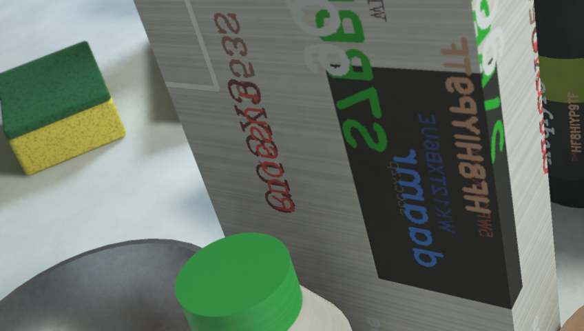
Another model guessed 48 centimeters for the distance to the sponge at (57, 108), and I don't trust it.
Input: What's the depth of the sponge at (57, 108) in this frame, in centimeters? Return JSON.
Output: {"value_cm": 46.8}
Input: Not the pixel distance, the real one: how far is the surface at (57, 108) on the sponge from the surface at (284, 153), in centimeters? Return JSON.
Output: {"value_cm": 28.3}
